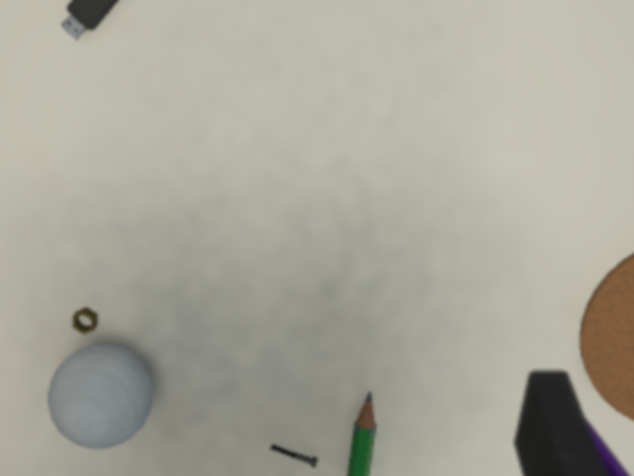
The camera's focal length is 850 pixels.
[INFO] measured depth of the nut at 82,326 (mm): 365
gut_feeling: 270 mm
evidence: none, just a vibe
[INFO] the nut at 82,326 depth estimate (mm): 365
